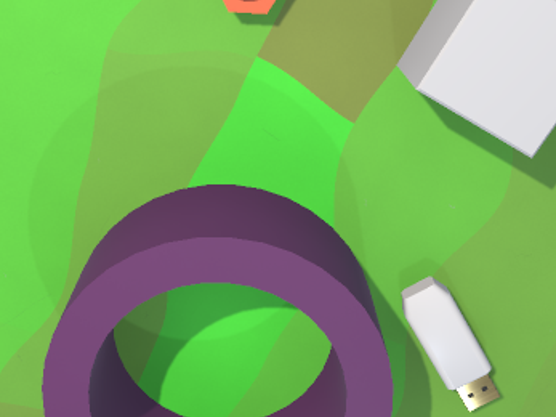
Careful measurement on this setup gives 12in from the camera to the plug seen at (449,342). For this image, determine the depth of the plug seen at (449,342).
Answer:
12in.
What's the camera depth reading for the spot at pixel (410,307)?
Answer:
11.9in.
